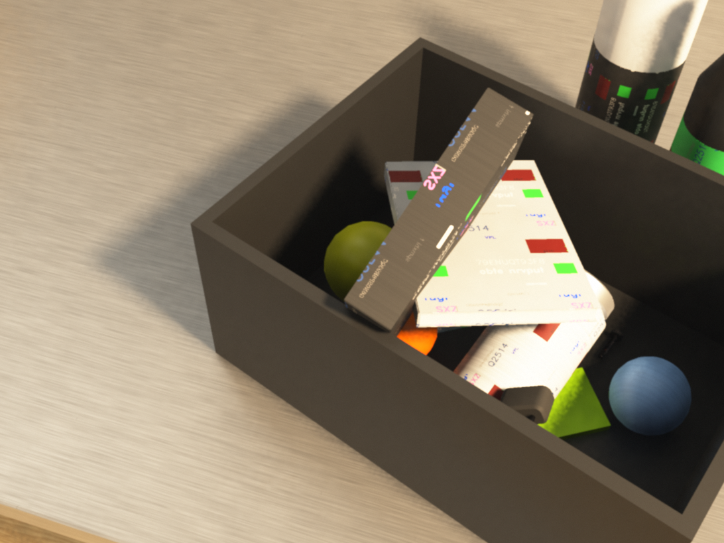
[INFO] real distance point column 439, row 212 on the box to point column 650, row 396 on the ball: 24 cm
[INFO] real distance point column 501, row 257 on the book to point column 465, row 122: 11 cm
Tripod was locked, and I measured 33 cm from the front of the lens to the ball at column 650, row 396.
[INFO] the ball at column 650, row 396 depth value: 33 cm
